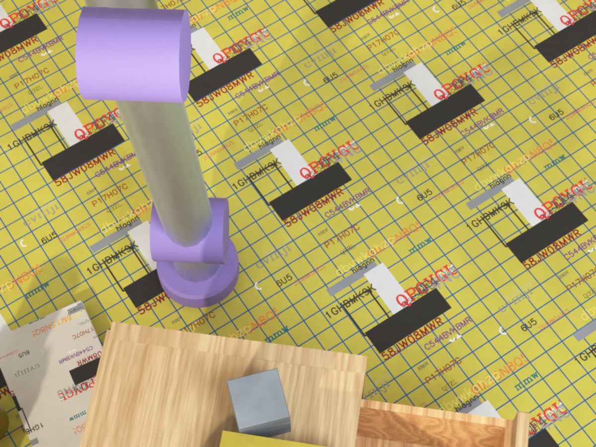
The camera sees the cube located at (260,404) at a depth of 111.3 centimeters.
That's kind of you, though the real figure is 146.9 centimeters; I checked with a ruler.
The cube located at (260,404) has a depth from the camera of 146.9 centimeters.
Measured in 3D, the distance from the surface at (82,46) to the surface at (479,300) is 94.3 centimeters.
